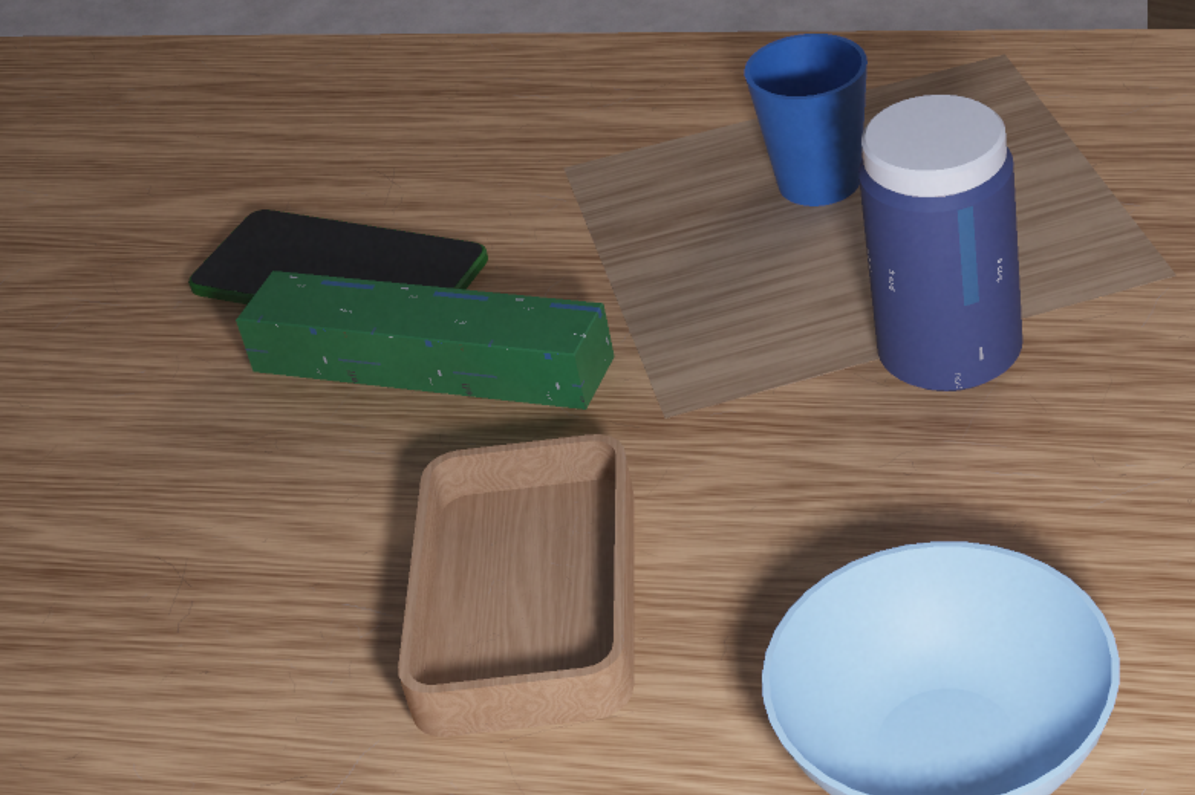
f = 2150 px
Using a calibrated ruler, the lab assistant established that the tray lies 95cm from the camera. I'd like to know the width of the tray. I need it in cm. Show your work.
Depth ≈ 95.0 cm (as stated)
Edge pixels: (409, 585), (634, 585)
Apparent span = 634 - 409 = 225 px
Actual span = depth × apparent span / focal length = 95.0 × 225 / 2150 = 9.9 cm
